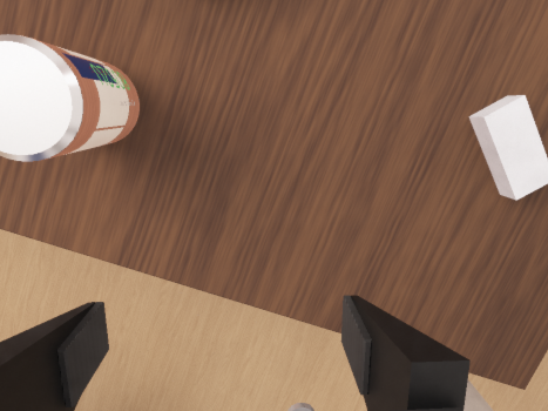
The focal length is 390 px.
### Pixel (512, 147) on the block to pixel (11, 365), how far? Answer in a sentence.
A string stretched from pixel (512, 147) on the block to pixel (11, 365) would measure 37.1 cm.

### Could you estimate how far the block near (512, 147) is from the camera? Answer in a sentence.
In camera coordinates, the block near (512, 147) has a depth of 33.4 cm.

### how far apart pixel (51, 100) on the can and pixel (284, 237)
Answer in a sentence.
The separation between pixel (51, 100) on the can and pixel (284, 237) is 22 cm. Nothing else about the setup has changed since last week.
The 3D distance between pixel (51, 100) on the can and pixel (284, 237) comes to 22 cm.

